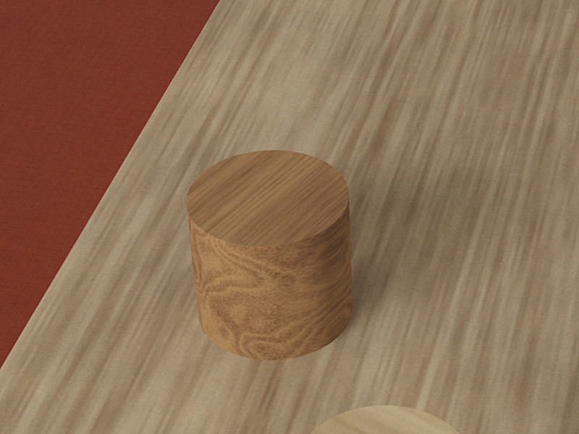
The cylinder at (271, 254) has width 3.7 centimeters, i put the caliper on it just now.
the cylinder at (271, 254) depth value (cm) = 38.2
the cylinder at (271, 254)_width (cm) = 3.7
